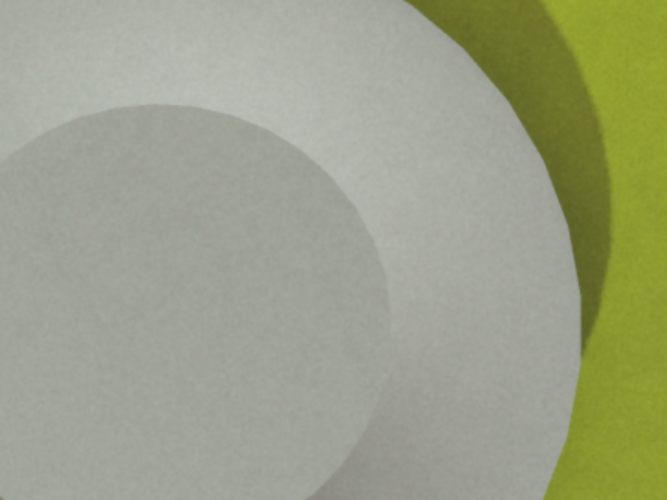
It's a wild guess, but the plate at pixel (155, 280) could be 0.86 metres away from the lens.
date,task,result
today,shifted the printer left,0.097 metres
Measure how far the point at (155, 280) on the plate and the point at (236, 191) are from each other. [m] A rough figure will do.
0.03
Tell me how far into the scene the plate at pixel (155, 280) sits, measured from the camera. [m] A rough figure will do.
0.41
